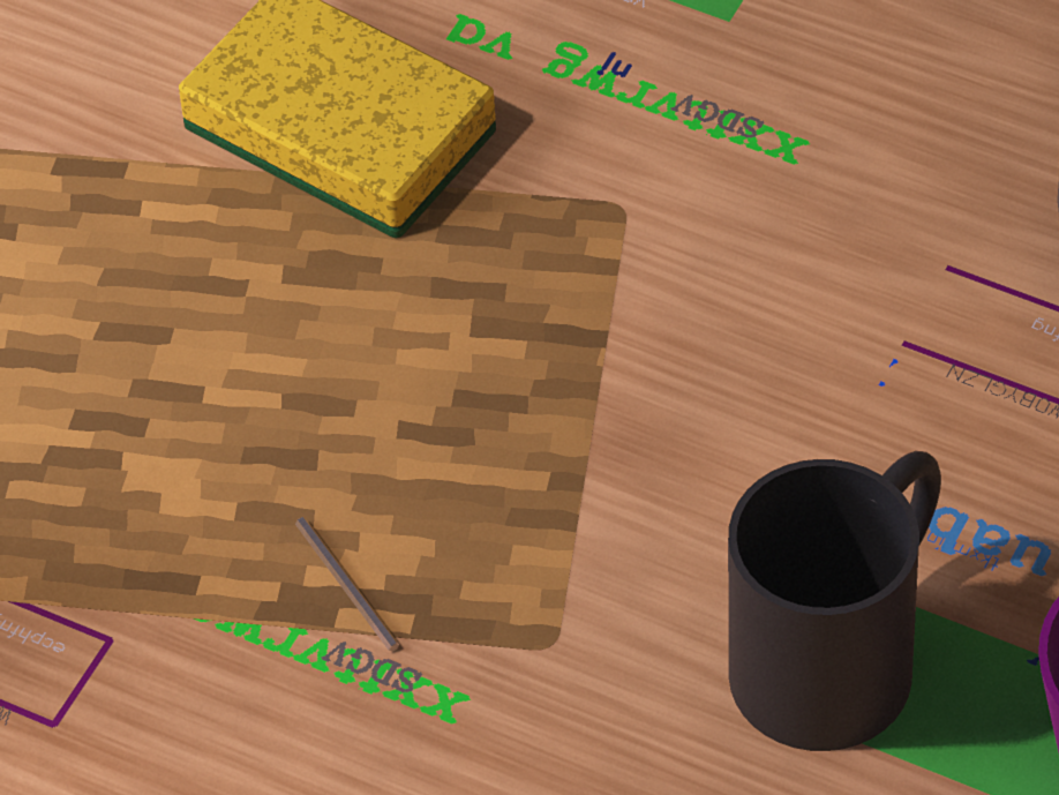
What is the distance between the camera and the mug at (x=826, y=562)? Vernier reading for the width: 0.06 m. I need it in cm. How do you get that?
Actual span ≈ 6.0 cm (from the question)
Endpoints: (728, 601), (915, 601)
Span in the image = 915 - 728 = 187 px
Focal length ≈ 4850 px
Distance from the camera = focal length * actual span / span in the image = 4850 * 6.0 / 187 = 155.6 cm
